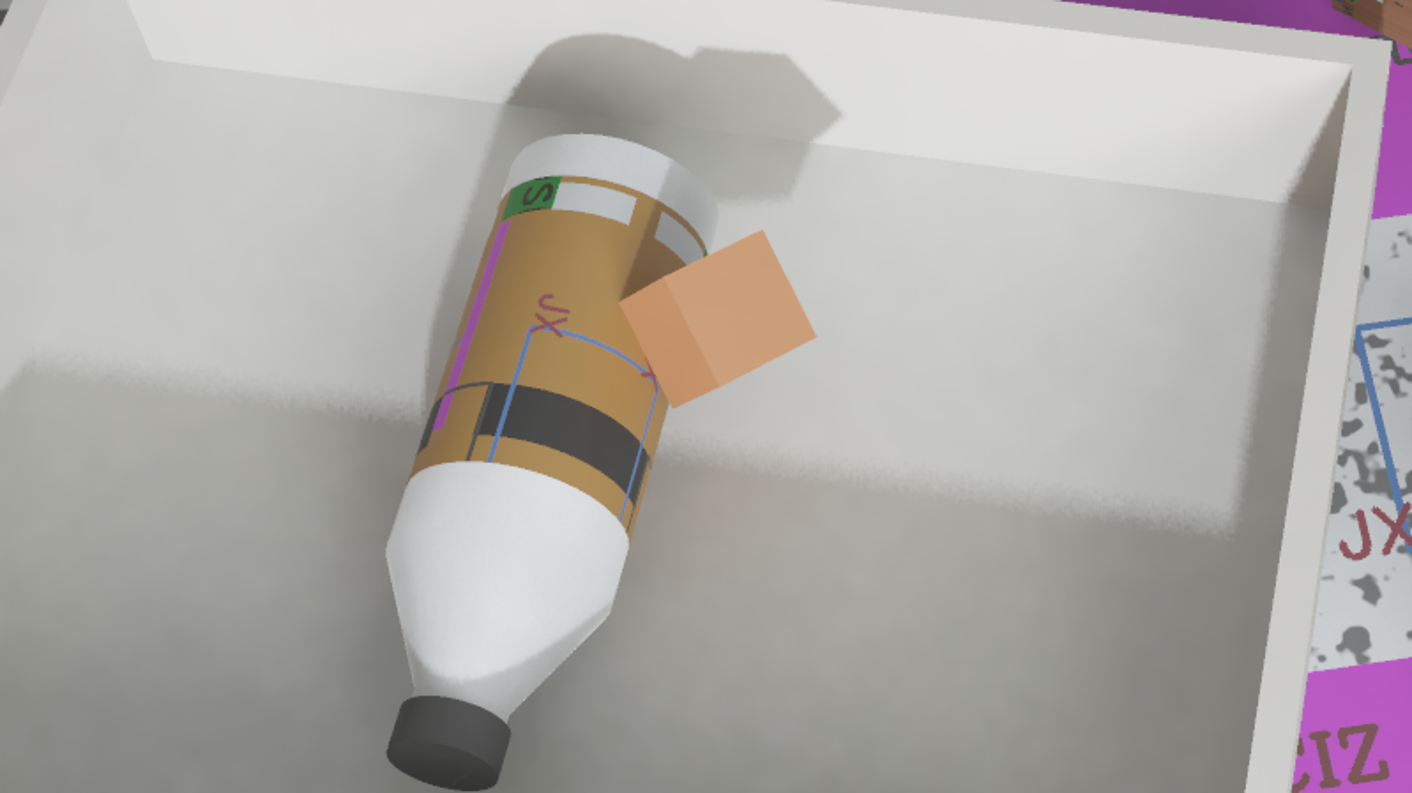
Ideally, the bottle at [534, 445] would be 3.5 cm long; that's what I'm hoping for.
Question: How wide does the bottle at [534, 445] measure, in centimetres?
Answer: about 6.2 cm

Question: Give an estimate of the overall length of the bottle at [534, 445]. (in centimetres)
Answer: about 19 cm

